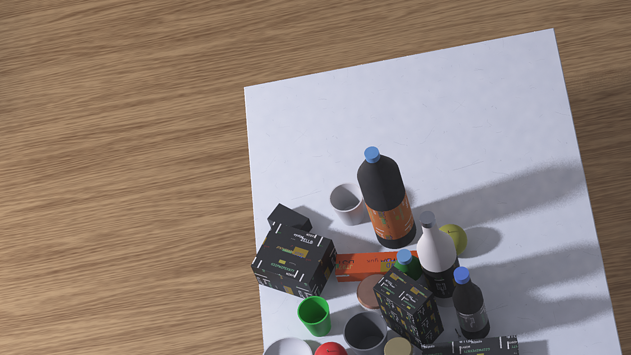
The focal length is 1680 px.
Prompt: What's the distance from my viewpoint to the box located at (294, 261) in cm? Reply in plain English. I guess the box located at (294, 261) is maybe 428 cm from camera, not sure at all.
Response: Maybe 355 cm.

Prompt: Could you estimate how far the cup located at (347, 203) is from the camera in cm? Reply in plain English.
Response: That's 368 cm.

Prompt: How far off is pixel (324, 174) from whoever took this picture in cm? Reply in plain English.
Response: 375 cm from the camera.

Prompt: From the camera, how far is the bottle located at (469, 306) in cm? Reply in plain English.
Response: Estimated at 333 cm.

